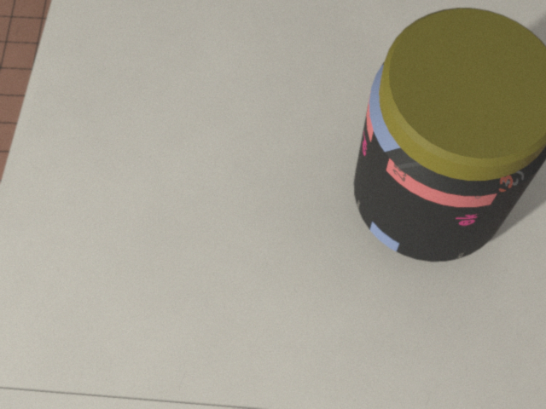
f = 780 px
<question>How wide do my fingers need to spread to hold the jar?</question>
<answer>Approx. 2.6 in.</answer>
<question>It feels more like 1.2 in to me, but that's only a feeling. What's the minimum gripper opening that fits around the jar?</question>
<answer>Approx. 2.6 in.</answer>
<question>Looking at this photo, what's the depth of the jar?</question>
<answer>Approx. 10.2 in.</answer>
